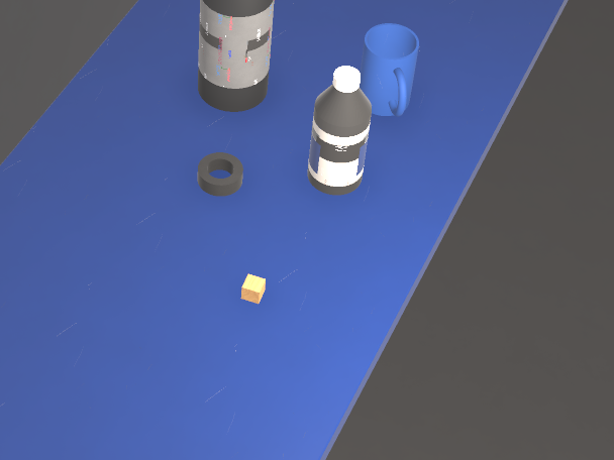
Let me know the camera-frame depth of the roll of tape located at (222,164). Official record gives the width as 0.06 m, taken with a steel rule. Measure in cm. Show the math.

True size = 6.0 cm (given)
Edges: (198, 174), (242, 174)
Size in pixels = 242 - 198 = 44 px
Focal length: about 1520 px
Distance = focal length * true size / size in pixels = 1520 * 6.0 / 44 = 207.3 cm
